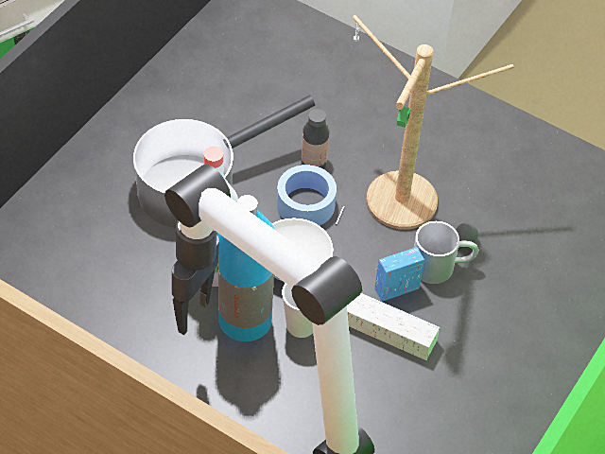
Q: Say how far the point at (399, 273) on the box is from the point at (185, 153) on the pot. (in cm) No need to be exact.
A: 47 cm.
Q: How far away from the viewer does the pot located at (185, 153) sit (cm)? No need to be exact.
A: 257 cm.
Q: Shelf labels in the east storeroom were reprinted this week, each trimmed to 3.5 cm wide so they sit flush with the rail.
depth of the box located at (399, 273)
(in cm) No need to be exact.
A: 236 cm.
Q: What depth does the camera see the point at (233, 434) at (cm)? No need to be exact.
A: 164 cm.
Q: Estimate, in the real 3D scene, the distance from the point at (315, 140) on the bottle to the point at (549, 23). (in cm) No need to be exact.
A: 158 cm.
